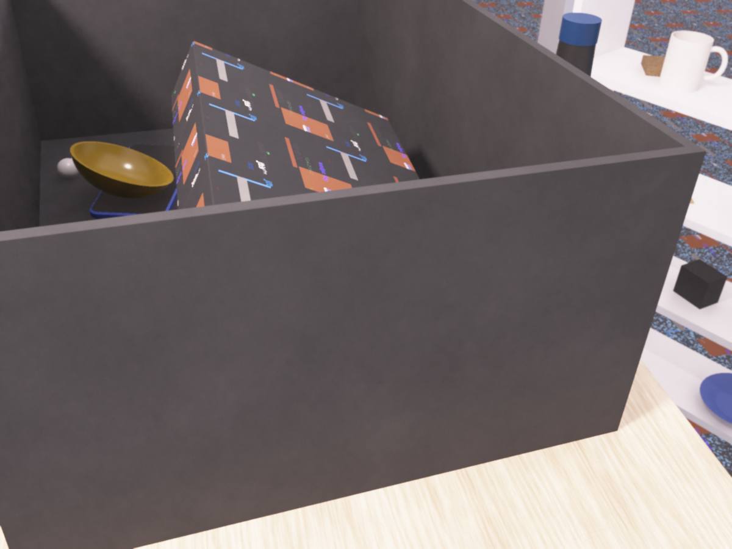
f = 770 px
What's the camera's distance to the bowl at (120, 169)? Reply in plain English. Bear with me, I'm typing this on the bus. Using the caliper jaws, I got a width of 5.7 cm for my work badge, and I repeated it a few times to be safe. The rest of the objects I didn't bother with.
Estimated at 80.4 cm.
